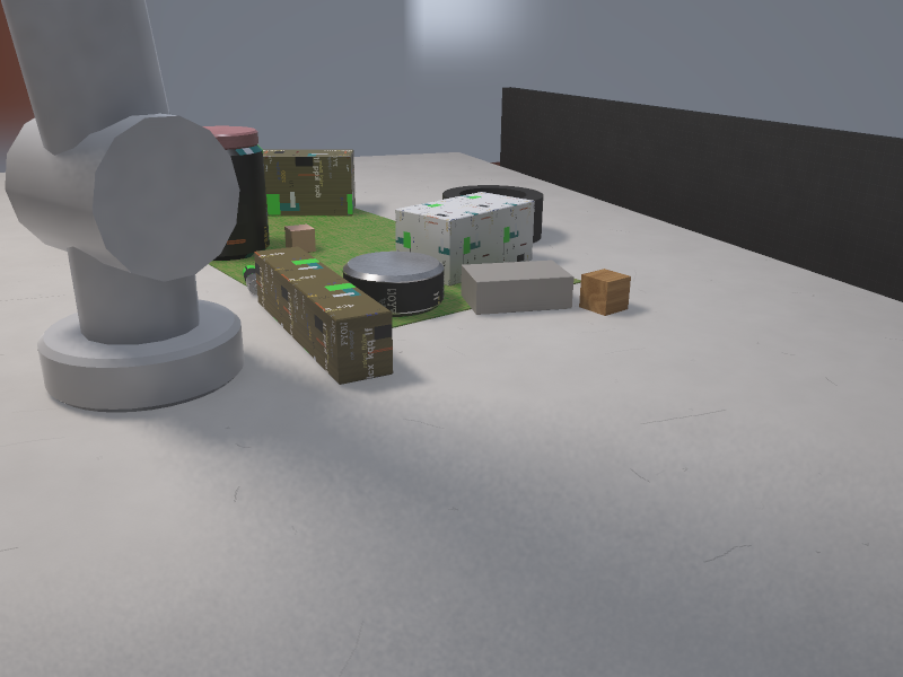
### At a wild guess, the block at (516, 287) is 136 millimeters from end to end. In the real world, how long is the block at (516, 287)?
93 millimeters

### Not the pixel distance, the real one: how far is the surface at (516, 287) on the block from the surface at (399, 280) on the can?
97 millimeters

